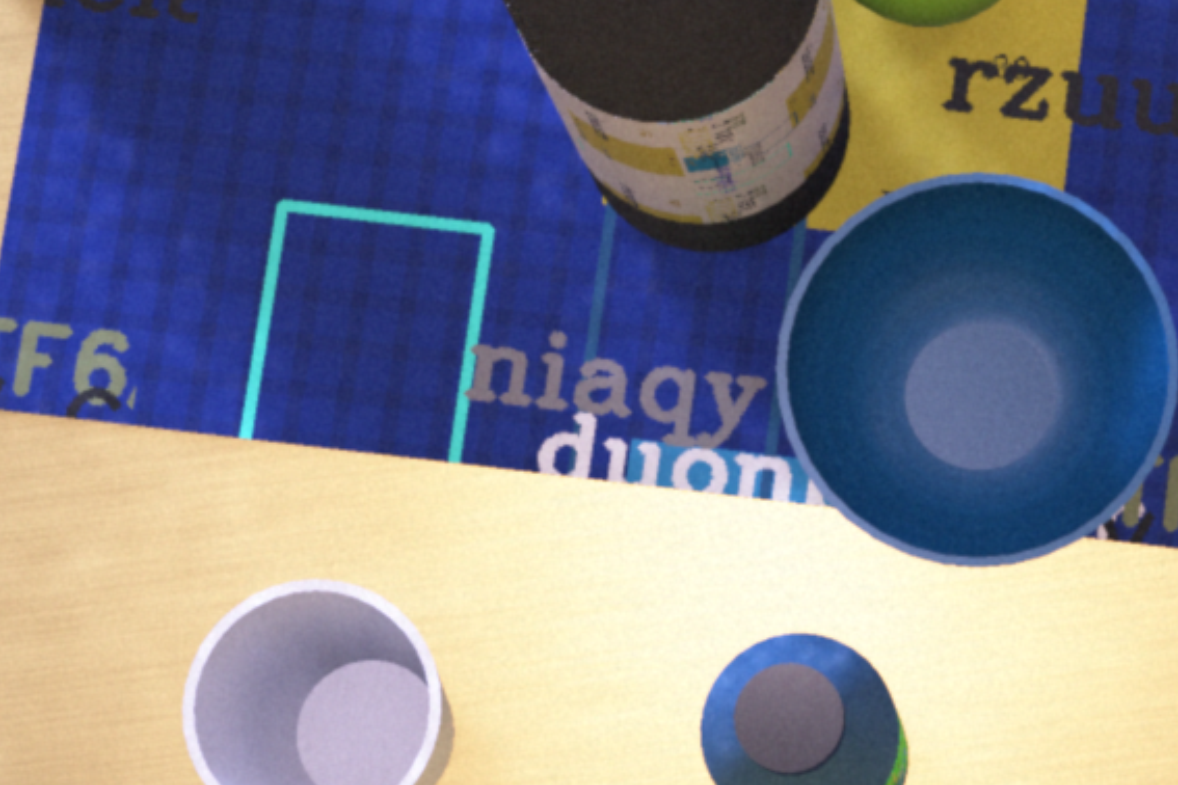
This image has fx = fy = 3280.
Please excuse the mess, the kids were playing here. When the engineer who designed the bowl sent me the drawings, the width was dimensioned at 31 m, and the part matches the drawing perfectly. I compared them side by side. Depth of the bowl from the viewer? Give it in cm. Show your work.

31 m can't be right, so I'll go by the picture.
Physical size ≈ 12.2 cm
Edges: (837, 229), (1118, 510)
Size in the image = √((1118 − 837)² + (510 − 229)²) = 397 px
Depth = focal length × physical size ÷ size in the image = 3280 × 12.2 ÷ 397 = 100.8 cm
